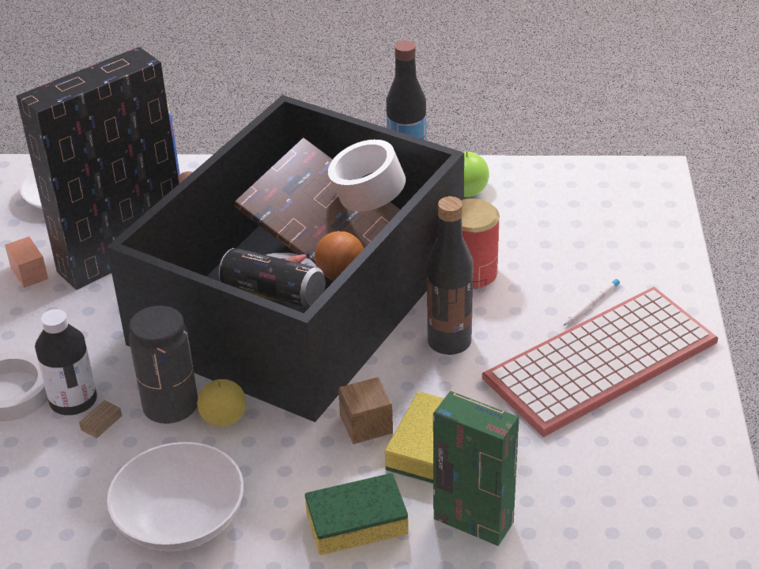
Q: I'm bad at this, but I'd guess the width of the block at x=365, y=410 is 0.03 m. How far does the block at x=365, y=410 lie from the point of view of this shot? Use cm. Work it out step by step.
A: True span ≈ 6.5 cm
Edge pixels: (341, 417), (391, 403)
Span in the image = √((391 - 341)² + (417 - 403)²) = 52 px
Focal length ≈ 1410 px
Distance = focal length · true span / span in the image = 1410 · 6.5 / 52 = 176.2 cm
